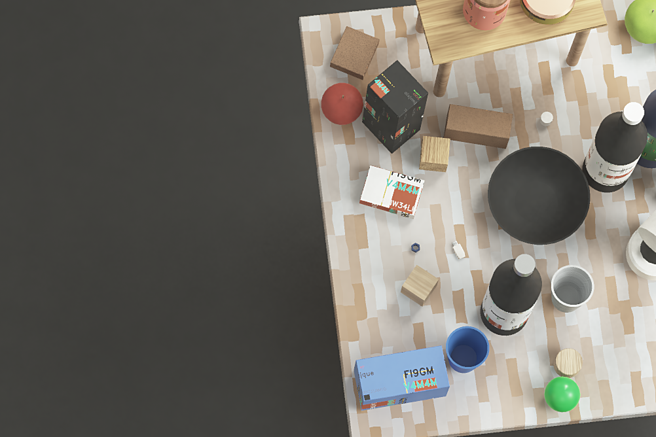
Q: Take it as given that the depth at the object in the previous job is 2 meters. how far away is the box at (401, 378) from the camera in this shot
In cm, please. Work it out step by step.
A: Physical size ≈ 7.8 cm
Opposite edges: (397, 353), (405, 402)
Size in pixels = √((405 - 397)² + (402 - 353)²) = 50 px
Focal length ≈ 2540 px
Depth = focal length · physical size / size in pixels = 2540 · 7.8 / 50 = 396.2 cm
